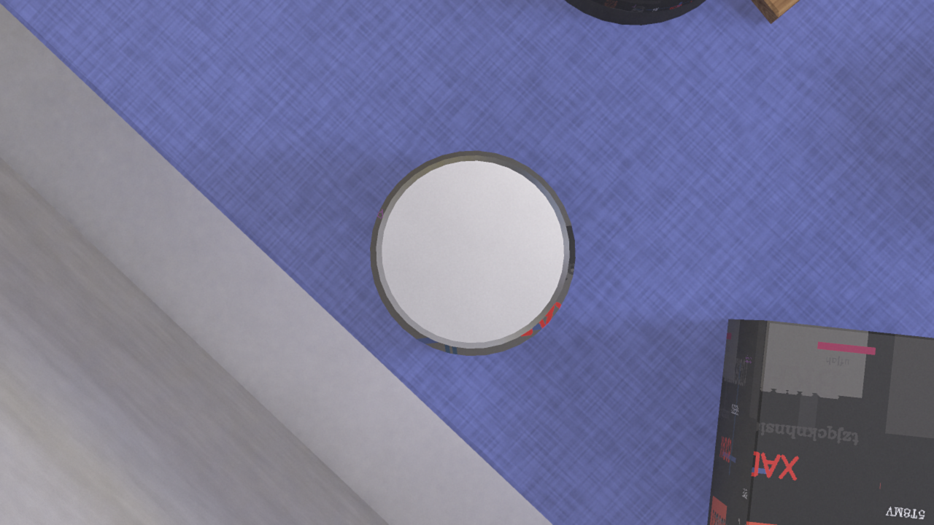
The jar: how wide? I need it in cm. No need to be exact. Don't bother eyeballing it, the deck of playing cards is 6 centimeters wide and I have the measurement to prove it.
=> It measures about 7 centimeters.
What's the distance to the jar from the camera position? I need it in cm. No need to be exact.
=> The camera is 79 centimeters from the jar.
